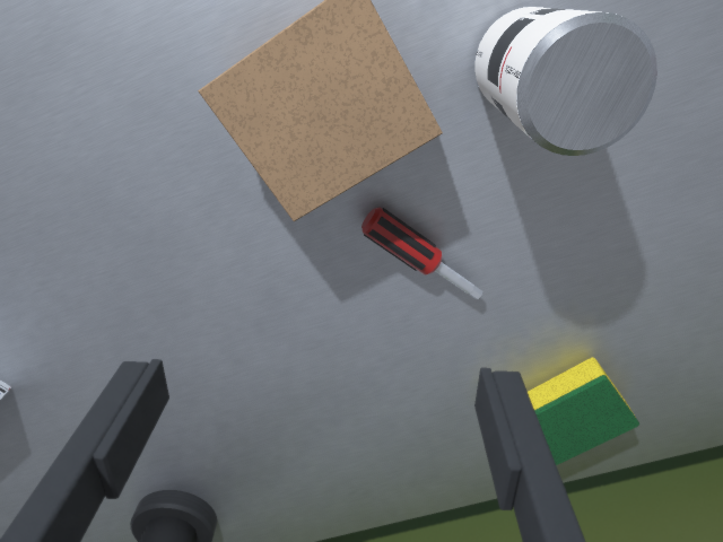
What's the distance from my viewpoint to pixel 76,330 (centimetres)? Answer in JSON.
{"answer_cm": 46.5}
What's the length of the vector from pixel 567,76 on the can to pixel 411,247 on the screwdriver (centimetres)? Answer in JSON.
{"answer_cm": 17.9}
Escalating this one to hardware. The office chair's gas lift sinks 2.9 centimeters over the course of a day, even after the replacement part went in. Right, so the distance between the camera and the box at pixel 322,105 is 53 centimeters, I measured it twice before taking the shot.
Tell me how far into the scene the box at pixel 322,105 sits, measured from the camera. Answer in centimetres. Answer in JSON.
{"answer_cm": 53}
